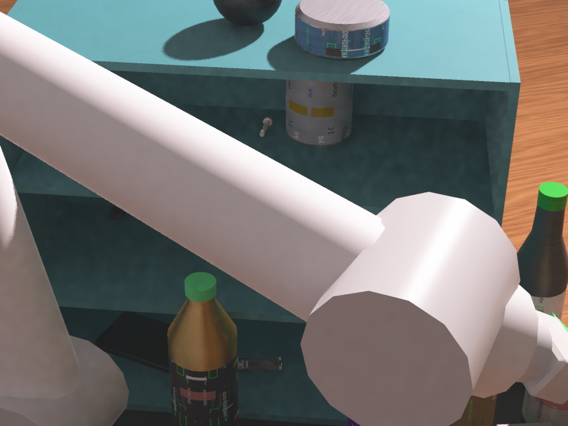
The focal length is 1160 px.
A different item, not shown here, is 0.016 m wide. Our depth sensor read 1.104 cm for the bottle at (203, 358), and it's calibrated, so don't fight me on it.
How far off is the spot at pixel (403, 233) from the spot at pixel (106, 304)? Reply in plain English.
Looks like 0.551 m.
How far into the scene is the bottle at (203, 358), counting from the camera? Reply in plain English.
It looks closer to 1.104 m, so I'd double-check that 1.104 cm.
